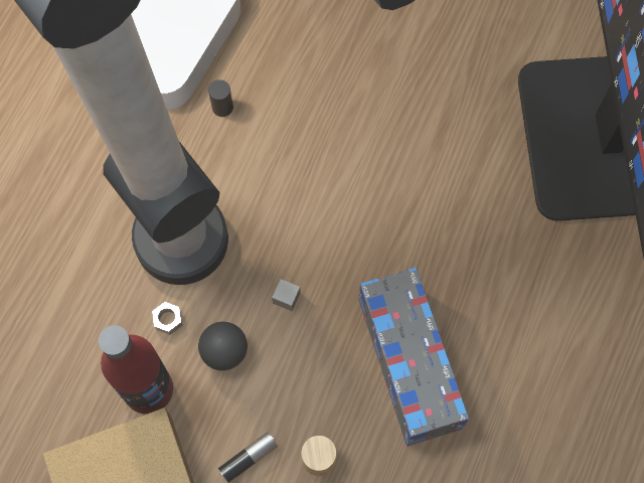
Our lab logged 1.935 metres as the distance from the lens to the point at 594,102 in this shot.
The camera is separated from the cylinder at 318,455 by 1.688 metres.
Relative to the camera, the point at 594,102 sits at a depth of 1.935 metres.
